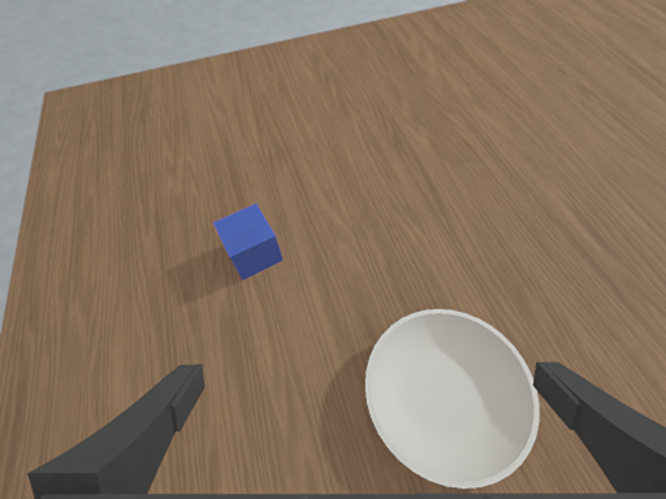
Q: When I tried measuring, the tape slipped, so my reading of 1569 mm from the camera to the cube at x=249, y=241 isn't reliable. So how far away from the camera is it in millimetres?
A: 271
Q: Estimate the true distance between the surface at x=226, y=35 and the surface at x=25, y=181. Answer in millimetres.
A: 1082
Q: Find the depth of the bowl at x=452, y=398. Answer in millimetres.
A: 237
